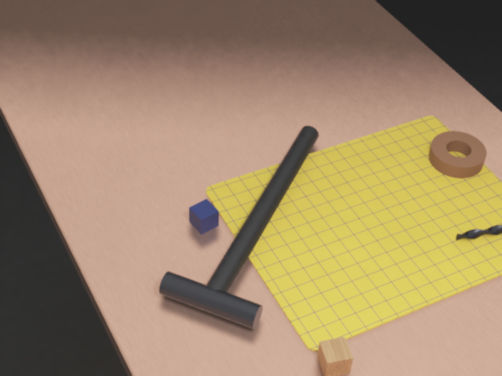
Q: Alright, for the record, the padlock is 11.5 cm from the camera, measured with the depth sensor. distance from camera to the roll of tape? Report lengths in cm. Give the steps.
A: Actual size ~ 6.8 cm
Edge pixels: (431, 146), (483, 162)
Size in the image = sqrt((483 - 431)**2 + (162 - 146)**2) = 54 px
Focal length ~ 850 px
Distance = focal length * actual size / size in the image = 850 * 6.8 / 54 = 107.0 cm
